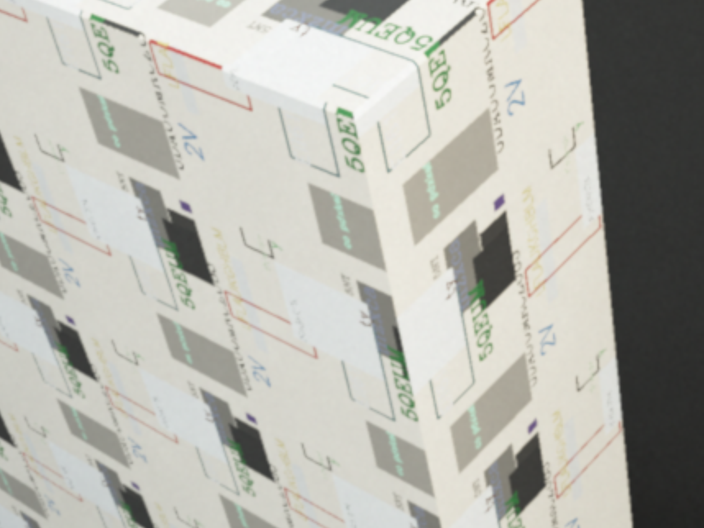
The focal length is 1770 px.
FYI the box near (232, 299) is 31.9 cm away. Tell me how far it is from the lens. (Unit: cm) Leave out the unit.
31.9

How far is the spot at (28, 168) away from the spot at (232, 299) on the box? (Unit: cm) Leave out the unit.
5.4

